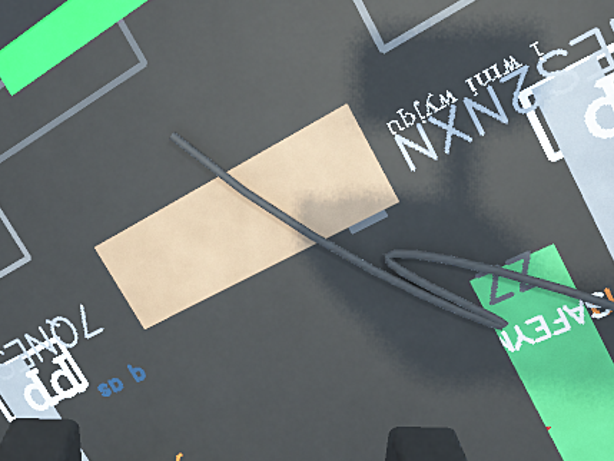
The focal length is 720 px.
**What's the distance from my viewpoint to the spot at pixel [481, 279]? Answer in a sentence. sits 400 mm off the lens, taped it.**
The z-distance from the camera to the spot at pixel [481, 279] is 400 mm.

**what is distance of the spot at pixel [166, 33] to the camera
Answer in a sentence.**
The depth of the spot at pixel [166, 33] is 396 mm.

